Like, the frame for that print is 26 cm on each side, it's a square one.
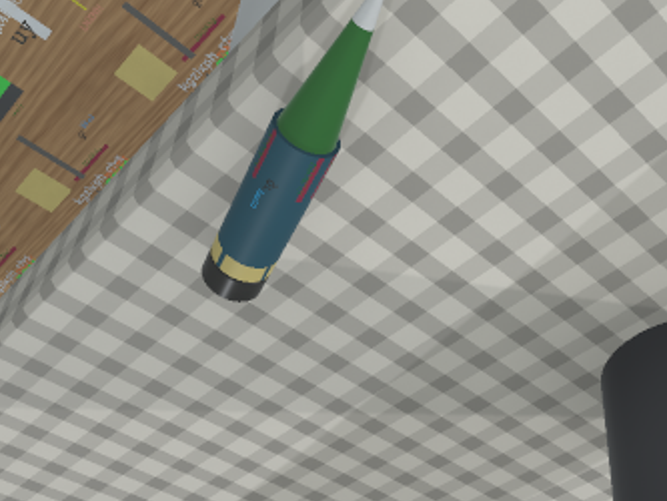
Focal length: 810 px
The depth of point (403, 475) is 29 cm.
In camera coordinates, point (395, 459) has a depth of 28 cm.
